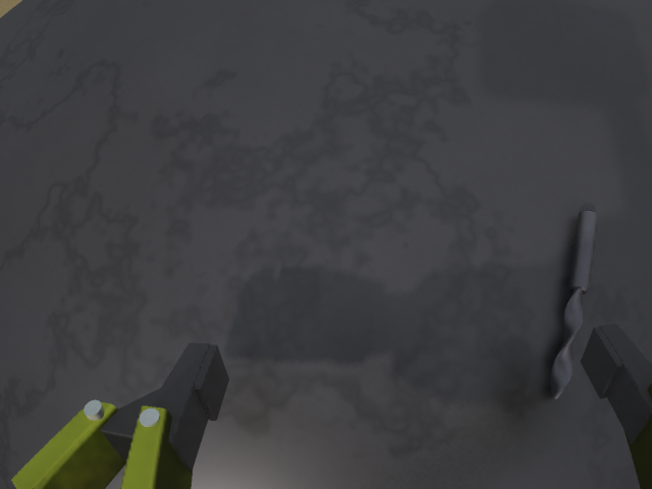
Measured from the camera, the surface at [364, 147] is 14.6 centimetres away.
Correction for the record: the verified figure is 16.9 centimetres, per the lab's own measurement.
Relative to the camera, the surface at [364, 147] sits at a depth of 16.9 centimetres.
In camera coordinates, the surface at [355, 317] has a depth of 14.8 centimetres.
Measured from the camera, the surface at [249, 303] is 15.3 centimetres away.
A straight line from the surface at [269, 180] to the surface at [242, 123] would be 3.3 centimetres long.
